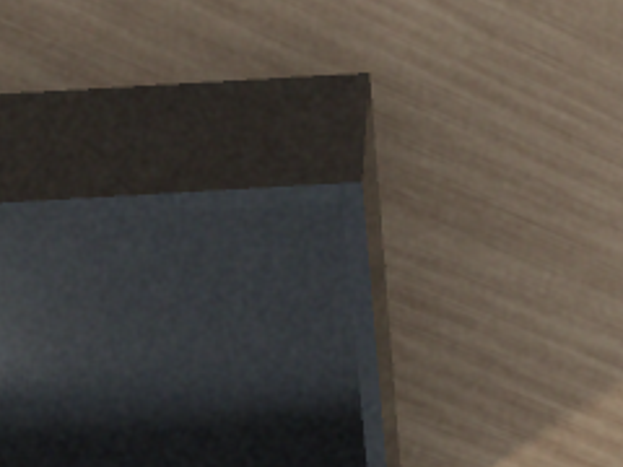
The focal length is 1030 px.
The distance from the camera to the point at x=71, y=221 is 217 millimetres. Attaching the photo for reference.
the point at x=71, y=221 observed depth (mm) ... 217
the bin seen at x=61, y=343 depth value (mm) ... 231
